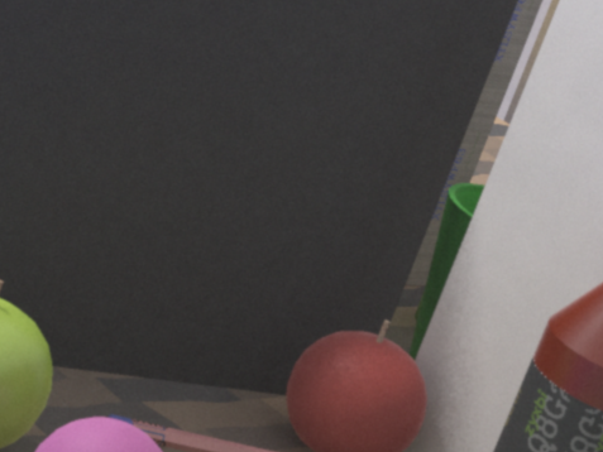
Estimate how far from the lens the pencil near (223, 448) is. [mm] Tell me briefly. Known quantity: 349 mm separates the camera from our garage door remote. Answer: Its depth is about 1132 mm.
